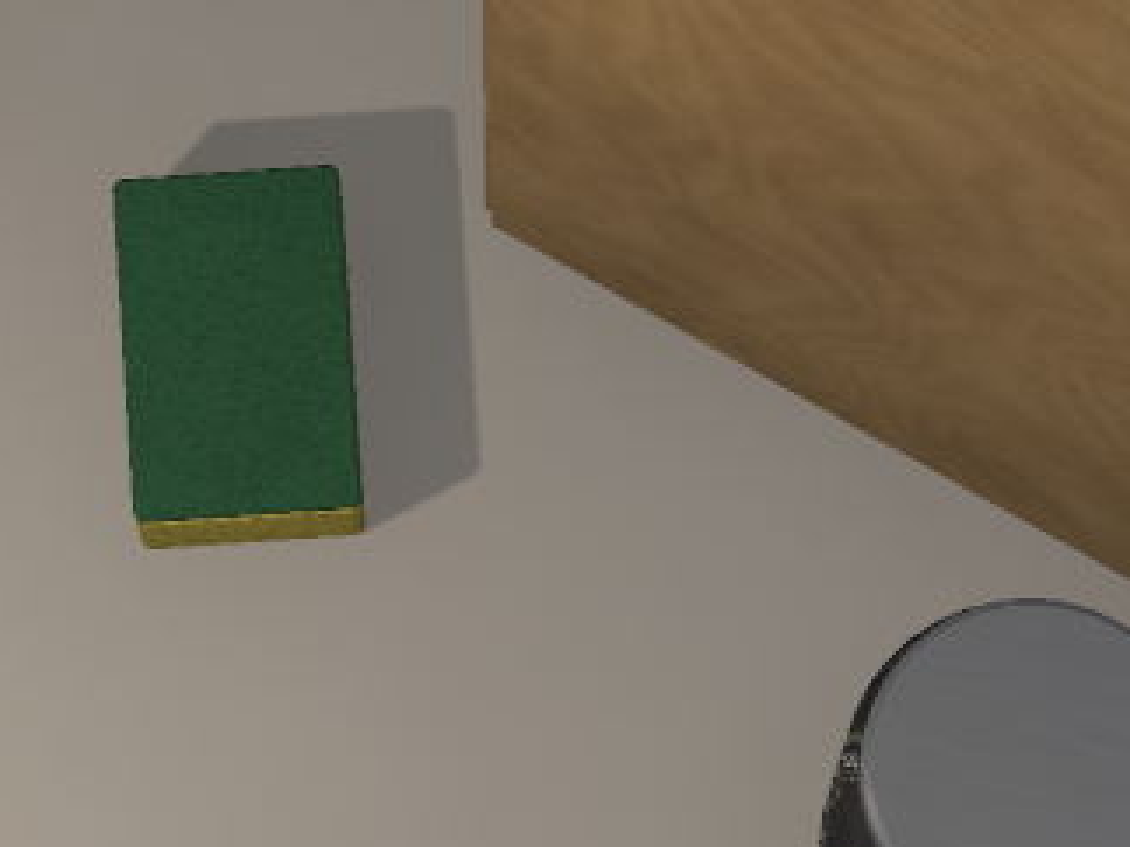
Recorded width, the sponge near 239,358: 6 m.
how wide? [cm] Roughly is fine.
About 6 cm, going by the photo. Is 6 m a typo?
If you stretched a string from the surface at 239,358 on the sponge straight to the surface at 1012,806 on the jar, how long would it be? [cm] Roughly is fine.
24 cm
